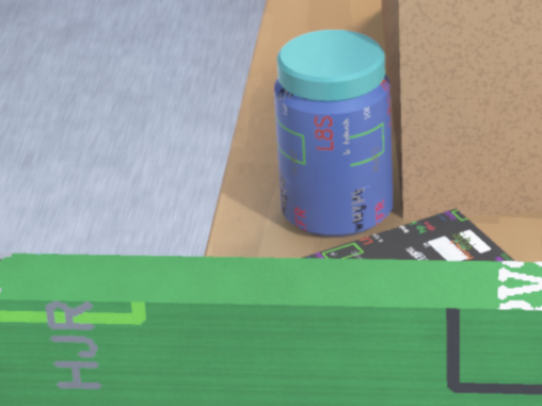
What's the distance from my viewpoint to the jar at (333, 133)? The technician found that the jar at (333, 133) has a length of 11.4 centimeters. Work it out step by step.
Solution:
Actual size = 11.4 cm (as stated)
Edges: (330, 30), (335, 236)
Size in pixels = √((335 - 330)² + (236 - 30)²) = 206 px
Focal length ≈ 2220 px
Distance from the camera = focal length × actual size / size in pixels = 2220 × 11.4 / 206 = 122.9 cm
